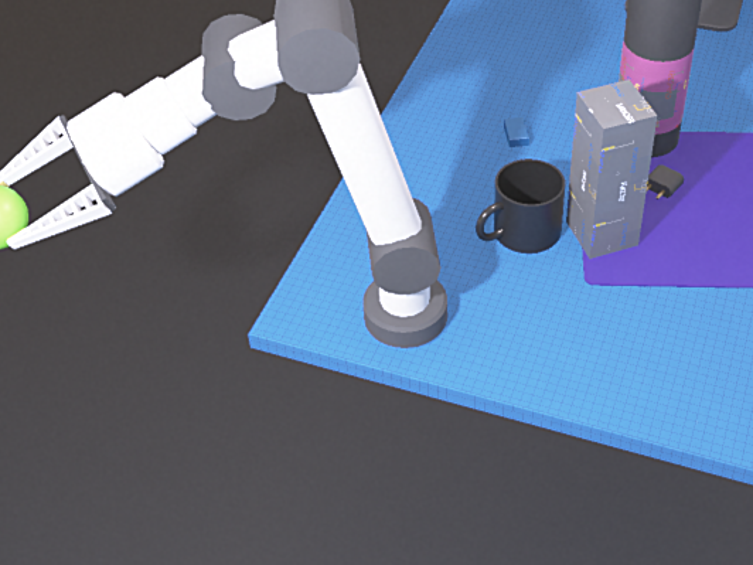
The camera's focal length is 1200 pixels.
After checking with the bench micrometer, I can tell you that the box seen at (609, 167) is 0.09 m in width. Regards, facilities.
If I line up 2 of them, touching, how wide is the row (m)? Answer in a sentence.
It works out to 0.18 m.

